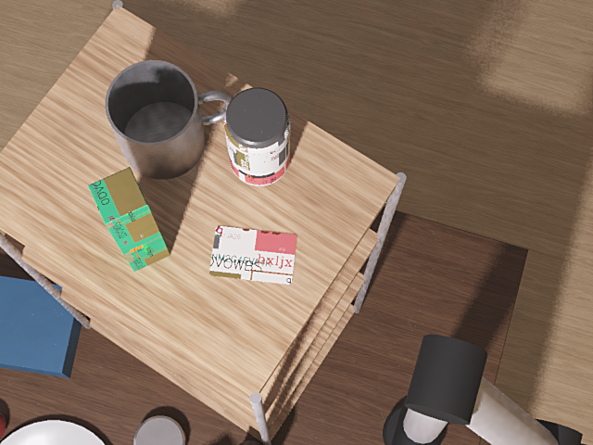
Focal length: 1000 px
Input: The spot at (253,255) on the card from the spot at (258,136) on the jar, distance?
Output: As the crow flies, the spot at (253,255) on the card to the spot at (258,136) on the jar is 5.8 inches.
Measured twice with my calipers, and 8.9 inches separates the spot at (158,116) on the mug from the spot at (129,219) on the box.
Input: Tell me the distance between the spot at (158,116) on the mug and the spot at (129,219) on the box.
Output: The Euclidean distance from the spot at (158,116) on the mug to the spot at (129,219) on the box measures 8.9 inches.
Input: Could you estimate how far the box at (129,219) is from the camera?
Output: The box at (129,219) is at a depth of 34.6 inches.
